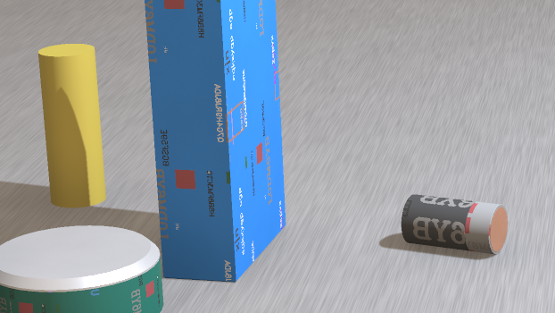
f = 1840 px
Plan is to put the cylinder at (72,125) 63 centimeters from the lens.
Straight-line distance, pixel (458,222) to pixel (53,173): 25 centimeters.
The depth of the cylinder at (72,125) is 105 centimeters.
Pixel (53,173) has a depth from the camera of 106 centimeters.
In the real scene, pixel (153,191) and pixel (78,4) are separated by 58 centimeters, point to point.
